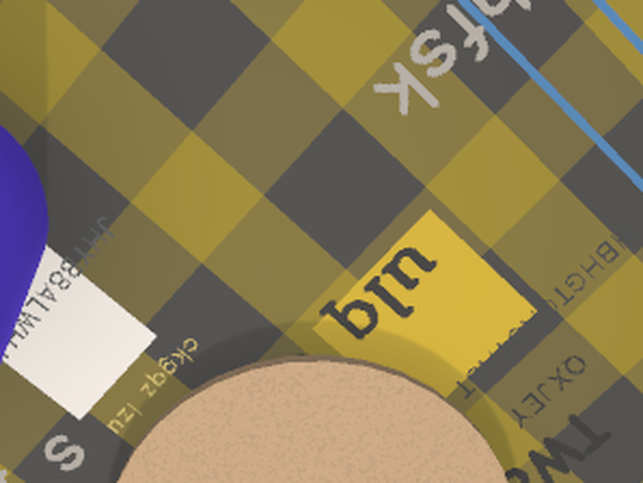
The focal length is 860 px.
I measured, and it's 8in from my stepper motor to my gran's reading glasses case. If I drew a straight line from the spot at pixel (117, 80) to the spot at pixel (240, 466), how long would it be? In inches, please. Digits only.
3.4
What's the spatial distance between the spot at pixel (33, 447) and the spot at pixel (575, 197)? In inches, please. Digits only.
5.1
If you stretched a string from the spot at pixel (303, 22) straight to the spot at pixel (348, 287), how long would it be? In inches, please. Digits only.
2.1
